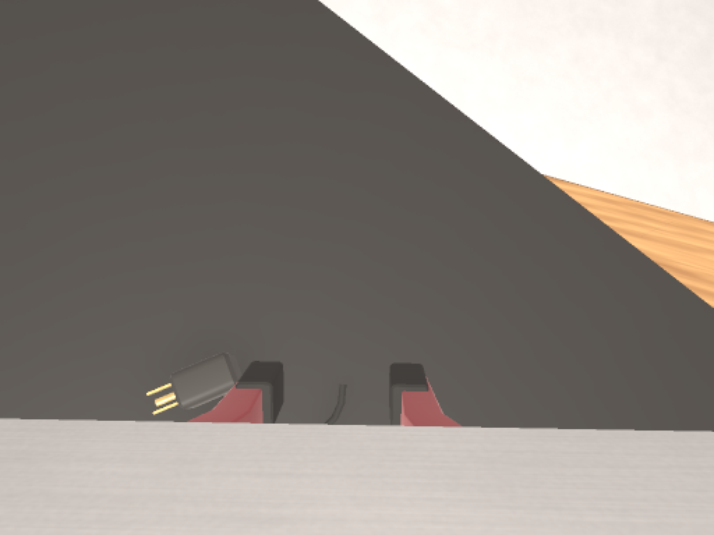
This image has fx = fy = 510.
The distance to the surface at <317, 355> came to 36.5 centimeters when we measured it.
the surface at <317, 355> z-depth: 36.5 centimeters
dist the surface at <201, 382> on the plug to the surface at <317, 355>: 8.3 centimeters
